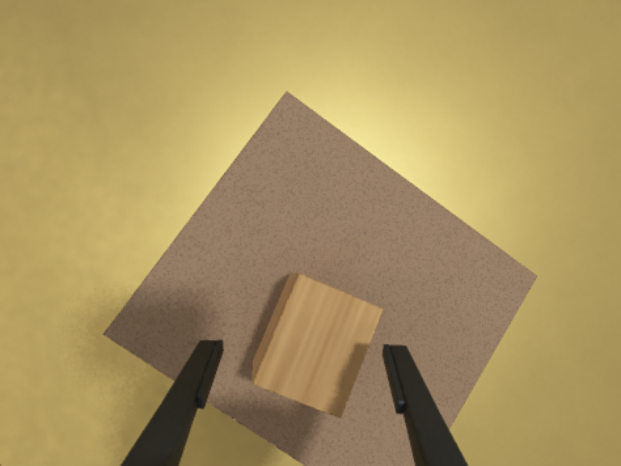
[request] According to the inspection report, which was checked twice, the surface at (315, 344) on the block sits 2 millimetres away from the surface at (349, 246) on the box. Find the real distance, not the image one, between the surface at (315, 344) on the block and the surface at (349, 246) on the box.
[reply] Roughly 67 millimetres. The 2 millimetres figure must have the wrong number or unit.
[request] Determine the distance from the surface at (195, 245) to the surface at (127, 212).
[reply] 66 millimetres.
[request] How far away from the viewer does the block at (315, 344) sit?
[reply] 167 millimetres.
